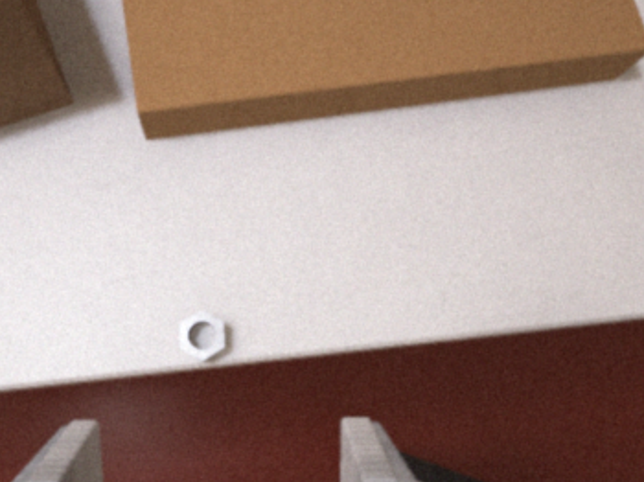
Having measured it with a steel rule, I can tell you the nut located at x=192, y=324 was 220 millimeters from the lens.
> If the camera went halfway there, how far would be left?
110 millimeters
